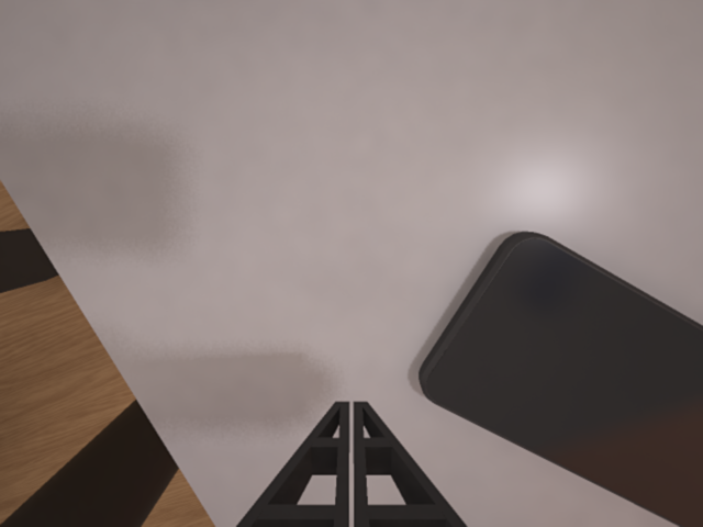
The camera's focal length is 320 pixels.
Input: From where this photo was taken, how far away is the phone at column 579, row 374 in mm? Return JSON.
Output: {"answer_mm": 122}
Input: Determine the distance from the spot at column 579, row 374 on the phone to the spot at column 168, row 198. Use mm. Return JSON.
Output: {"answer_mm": 170}
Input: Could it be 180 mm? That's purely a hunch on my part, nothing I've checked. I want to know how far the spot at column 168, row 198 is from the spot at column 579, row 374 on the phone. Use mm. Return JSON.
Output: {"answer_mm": 170}
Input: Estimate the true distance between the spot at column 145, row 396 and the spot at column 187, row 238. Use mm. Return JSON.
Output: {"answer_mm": 74}
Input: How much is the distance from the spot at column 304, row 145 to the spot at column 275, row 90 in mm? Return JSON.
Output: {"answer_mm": 21}
